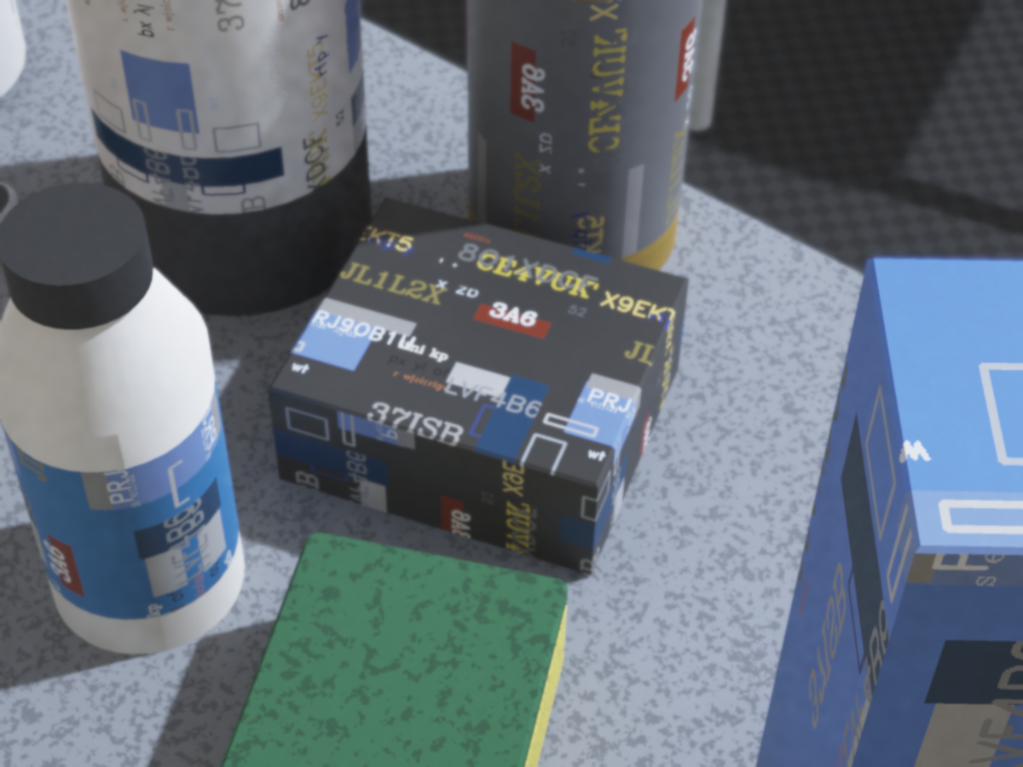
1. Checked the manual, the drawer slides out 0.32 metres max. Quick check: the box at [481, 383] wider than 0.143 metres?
no
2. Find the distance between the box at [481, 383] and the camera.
Close to 0.464 metres.
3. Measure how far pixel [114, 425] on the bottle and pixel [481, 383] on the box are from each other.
Estimated: 0.105 metres.
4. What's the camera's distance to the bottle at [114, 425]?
Estimated at 0.392 metres.
